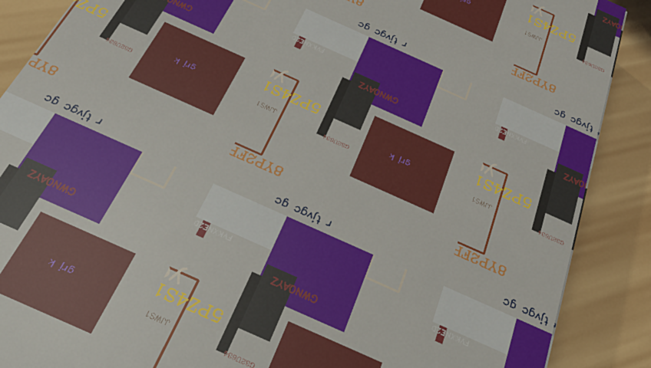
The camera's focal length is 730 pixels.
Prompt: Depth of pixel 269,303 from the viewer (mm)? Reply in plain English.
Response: The camera is separated from pixel 269,303 by 179 mm.

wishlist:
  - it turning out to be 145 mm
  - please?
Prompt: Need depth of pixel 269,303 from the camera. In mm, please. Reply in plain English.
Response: Seen from the camera, pixel 269,303 lies at a depth of 179 mm.

